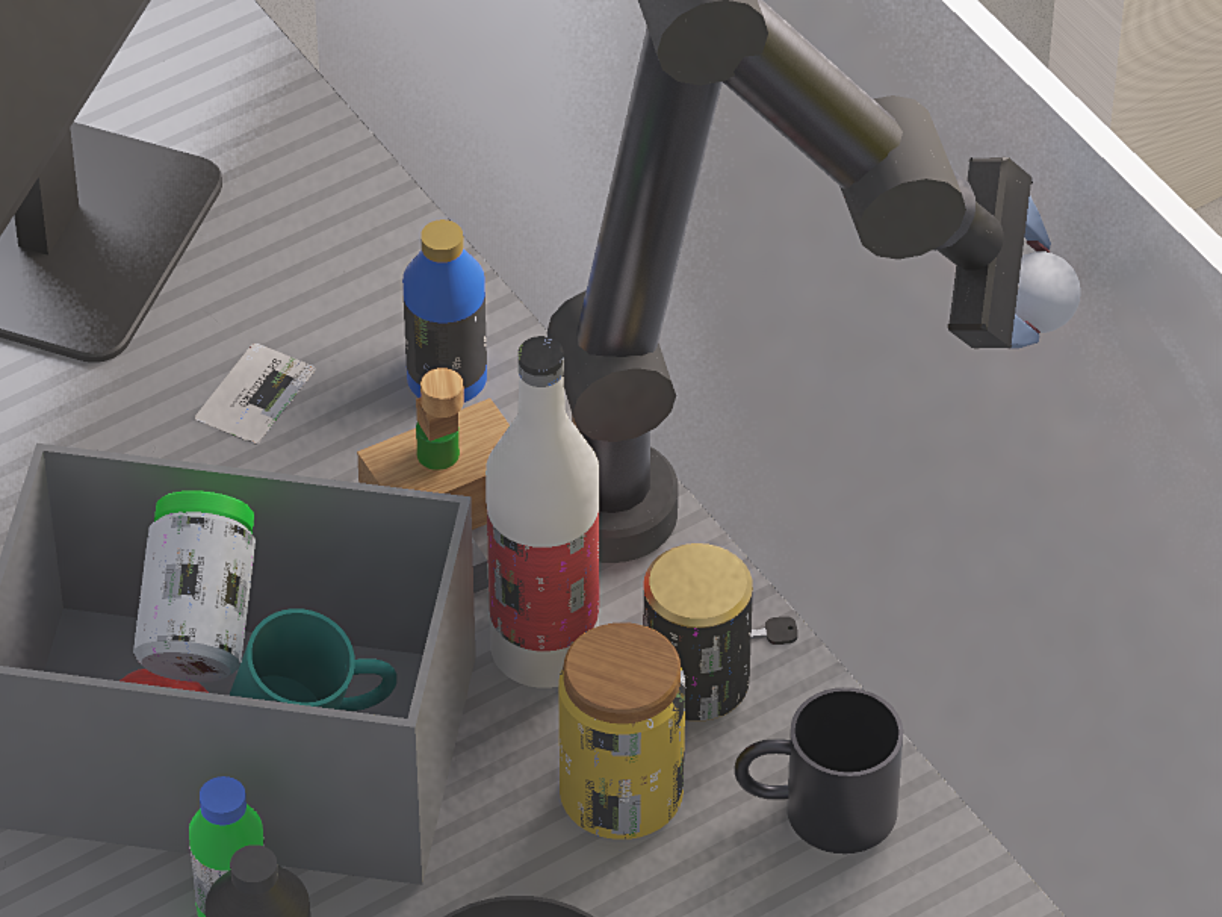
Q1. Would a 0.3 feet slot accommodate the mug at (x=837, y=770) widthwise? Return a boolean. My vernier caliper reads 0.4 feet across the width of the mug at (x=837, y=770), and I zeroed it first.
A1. False

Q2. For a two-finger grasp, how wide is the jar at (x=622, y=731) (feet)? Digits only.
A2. 0.4

